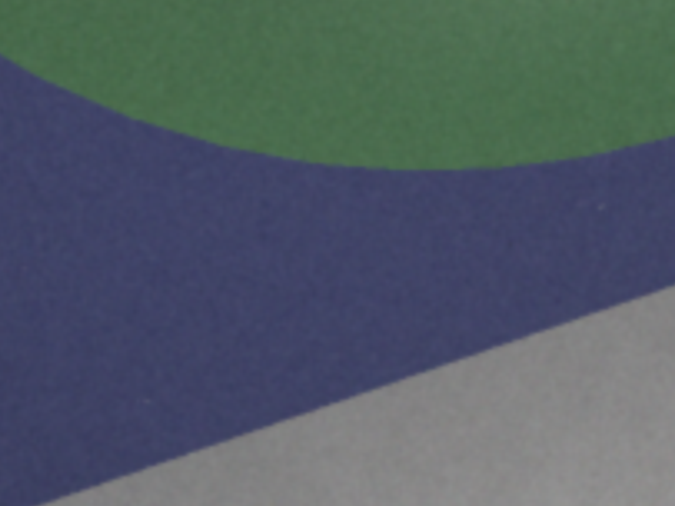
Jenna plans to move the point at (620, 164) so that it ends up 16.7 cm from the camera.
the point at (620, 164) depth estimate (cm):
31.2
